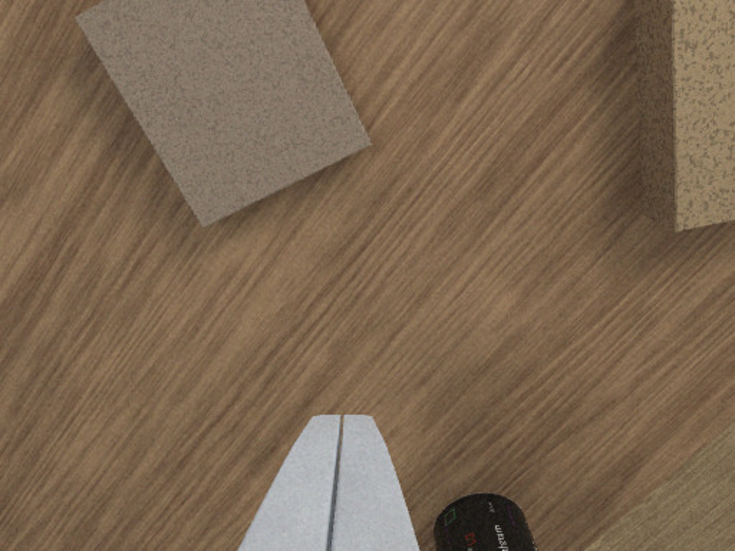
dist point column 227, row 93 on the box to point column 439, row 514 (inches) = 12
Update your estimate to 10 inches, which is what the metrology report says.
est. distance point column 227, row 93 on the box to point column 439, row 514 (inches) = 10
